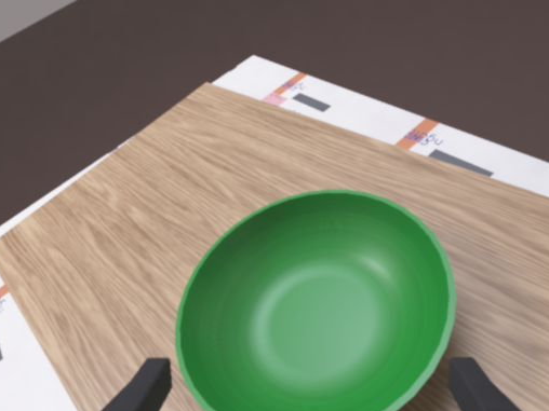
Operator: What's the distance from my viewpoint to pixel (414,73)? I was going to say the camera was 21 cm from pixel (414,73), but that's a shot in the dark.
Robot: 163 cm.
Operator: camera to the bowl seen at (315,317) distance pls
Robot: 24 cm.
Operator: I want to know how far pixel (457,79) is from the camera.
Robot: 152 cm.
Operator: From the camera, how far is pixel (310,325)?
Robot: 24 cm.
